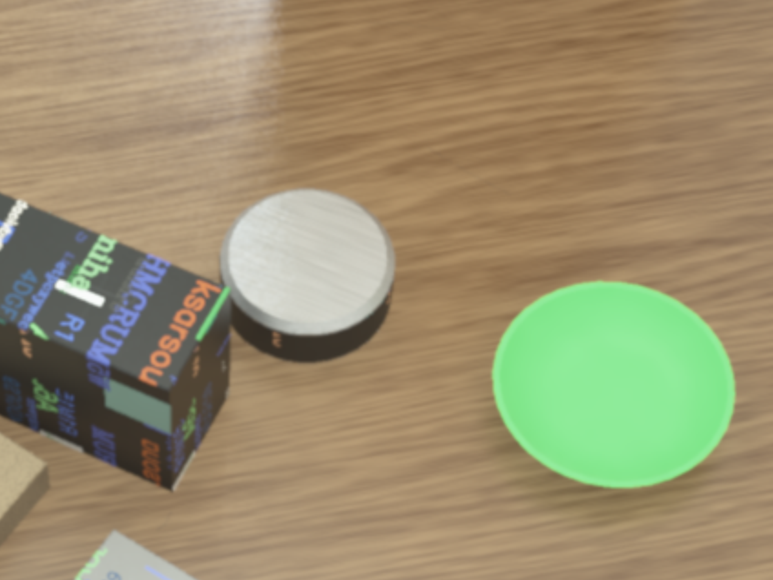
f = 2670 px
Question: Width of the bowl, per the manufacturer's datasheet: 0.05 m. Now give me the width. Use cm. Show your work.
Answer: Physical size = 5.0 cm, as given
So the width is 5.0 cm.
